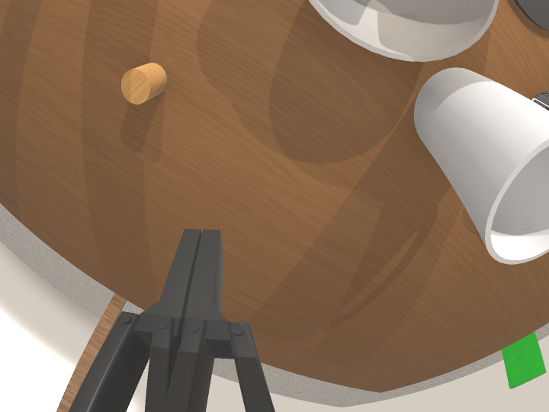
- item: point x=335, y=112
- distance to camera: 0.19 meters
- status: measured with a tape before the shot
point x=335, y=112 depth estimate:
0.19 meters
